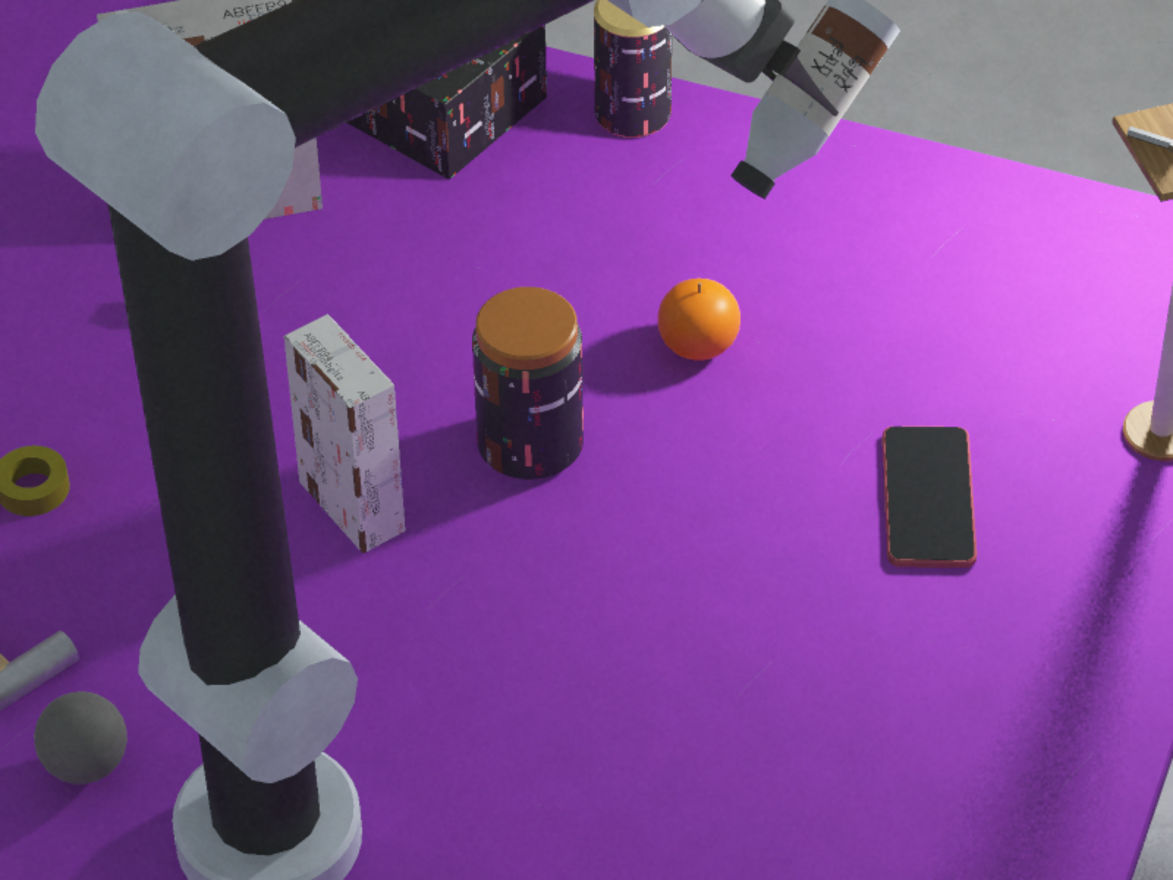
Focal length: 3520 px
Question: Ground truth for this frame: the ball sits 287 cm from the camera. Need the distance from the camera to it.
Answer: 287 cm

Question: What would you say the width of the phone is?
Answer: roughly 8 cm

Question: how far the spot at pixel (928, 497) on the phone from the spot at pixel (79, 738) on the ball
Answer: roughly 78 cm

